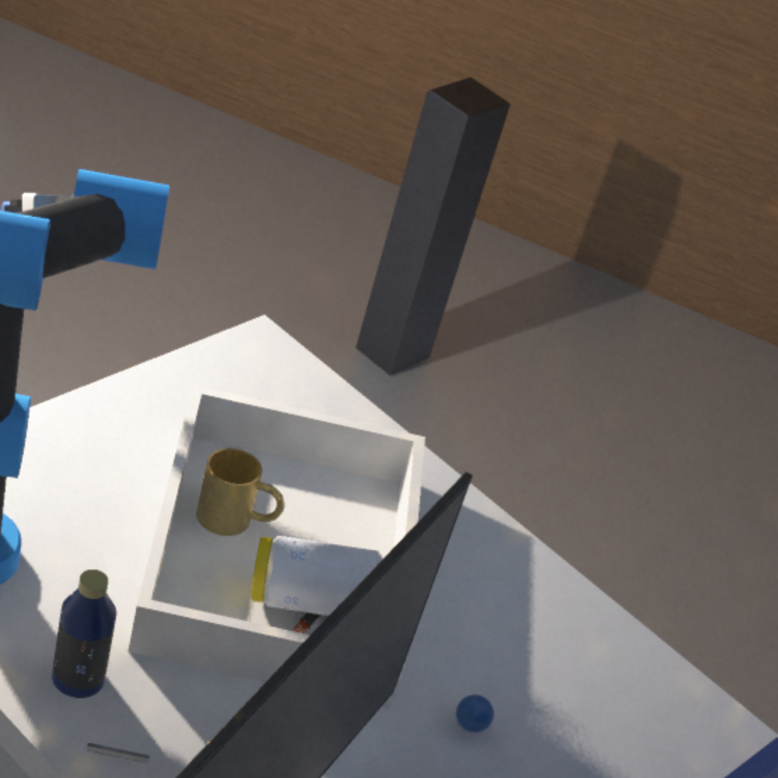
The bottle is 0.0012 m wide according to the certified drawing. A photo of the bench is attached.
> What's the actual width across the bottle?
Roughly 0.06 m. The 0.0012 m figure must have the wrong number or unit.
